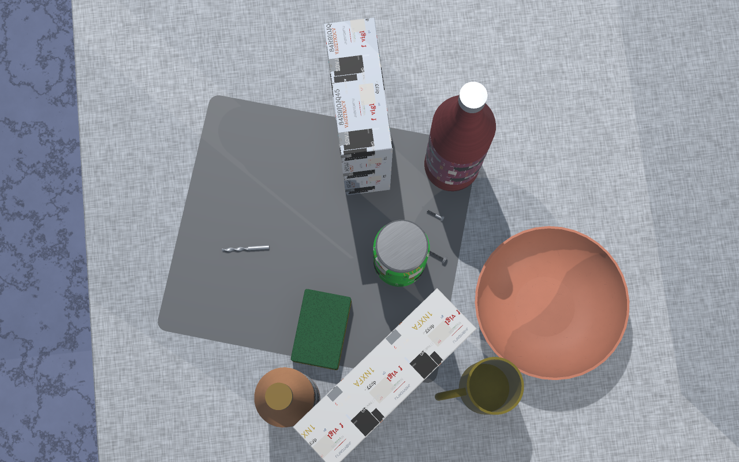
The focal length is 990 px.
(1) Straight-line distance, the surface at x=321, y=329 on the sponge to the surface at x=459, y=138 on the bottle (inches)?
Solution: roughly 12.7 in
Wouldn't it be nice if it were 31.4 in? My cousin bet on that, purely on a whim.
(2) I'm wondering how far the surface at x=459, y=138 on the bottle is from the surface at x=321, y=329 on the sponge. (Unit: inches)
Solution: roughly 12.7 in
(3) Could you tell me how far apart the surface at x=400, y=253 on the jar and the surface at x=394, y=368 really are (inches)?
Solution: roughly 9.2 in
